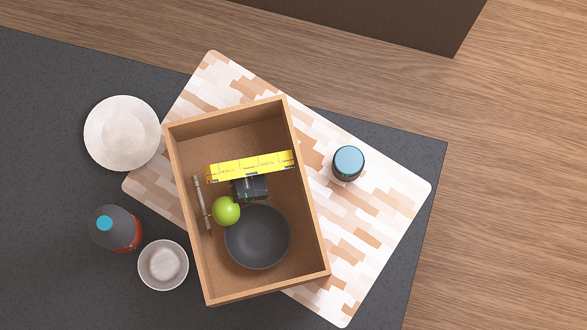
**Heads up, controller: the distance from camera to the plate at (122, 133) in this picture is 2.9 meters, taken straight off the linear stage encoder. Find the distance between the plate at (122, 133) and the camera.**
2.9 meters

